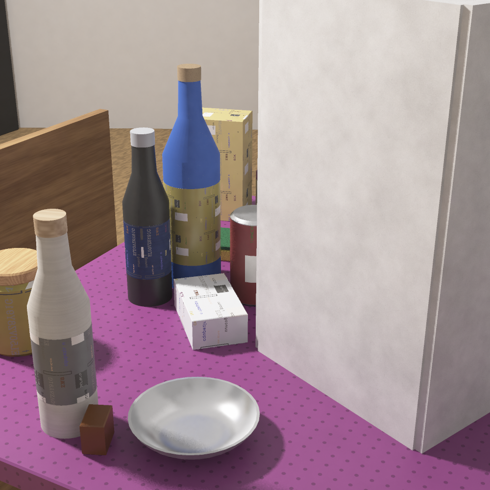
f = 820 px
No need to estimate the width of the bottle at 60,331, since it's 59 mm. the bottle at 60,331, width 59 mm
